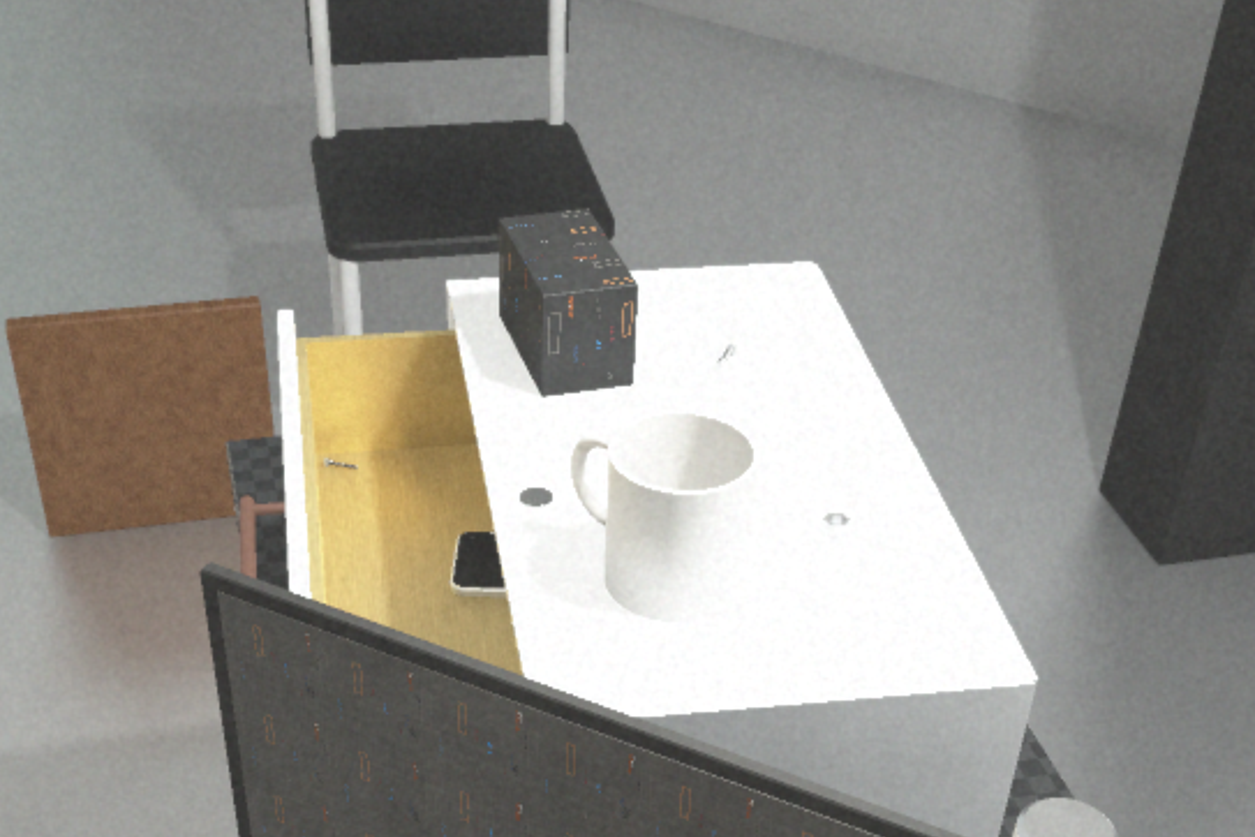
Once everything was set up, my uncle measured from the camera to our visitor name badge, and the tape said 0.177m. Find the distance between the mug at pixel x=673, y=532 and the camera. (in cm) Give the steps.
True size ≈ 9.5 cm
Endpoints: (595, 517), (752, 517)
Apparent size = 752 − 595 = 157 px
Focal length ≈ 1770 px
Depth = focal length × true size / apparent size = 1770 × 9.5 / 157 = 107.1 cm
